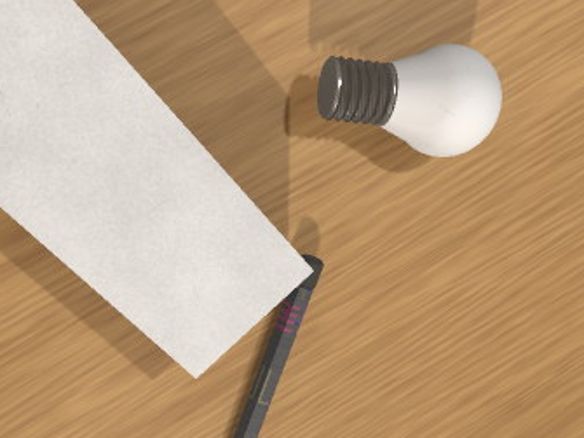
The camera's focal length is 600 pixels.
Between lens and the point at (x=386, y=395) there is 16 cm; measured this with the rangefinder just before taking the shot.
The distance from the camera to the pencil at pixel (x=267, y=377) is 14 cm.
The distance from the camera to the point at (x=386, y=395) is 16 cm.
